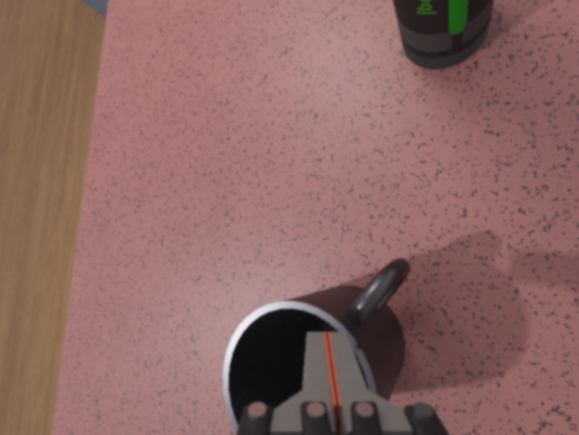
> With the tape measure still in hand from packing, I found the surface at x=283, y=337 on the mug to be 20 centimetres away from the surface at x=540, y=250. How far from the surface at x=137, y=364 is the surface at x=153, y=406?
4.9 centimetres.
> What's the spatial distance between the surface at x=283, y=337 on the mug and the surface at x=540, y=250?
20 centimetres.
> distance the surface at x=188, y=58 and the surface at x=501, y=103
35.7 centimetres.
